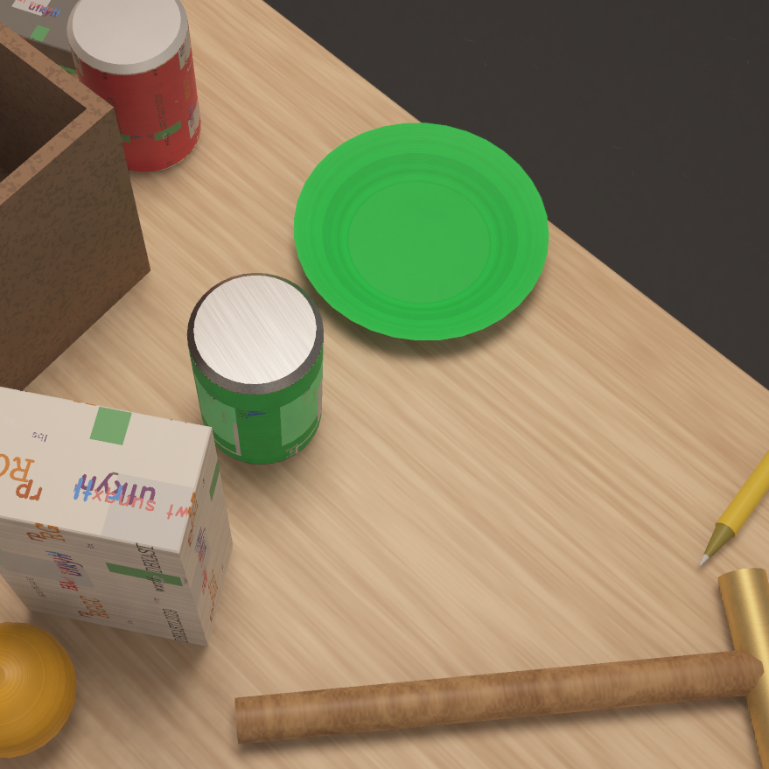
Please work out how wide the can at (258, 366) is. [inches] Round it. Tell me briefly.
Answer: About 3 in.
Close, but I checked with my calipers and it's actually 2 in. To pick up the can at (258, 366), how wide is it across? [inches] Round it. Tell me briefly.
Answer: 2 in
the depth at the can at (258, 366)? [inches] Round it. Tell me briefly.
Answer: 19 in.
